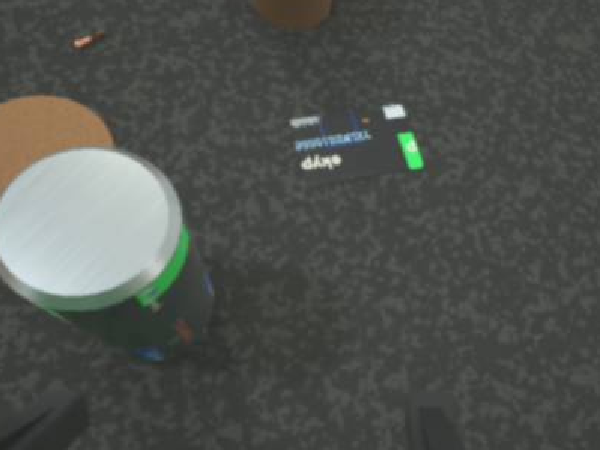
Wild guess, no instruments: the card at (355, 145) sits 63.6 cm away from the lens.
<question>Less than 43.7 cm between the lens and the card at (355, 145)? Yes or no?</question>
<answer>yes</answer>
